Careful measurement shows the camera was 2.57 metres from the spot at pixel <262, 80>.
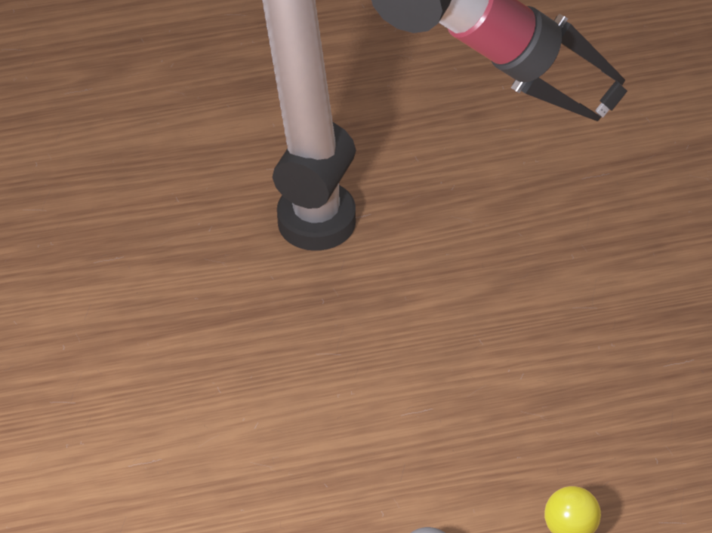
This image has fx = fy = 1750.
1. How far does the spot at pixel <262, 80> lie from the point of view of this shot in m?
2.57 metres.
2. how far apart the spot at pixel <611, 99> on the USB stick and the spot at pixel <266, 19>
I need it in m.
Around 0.43 metres.
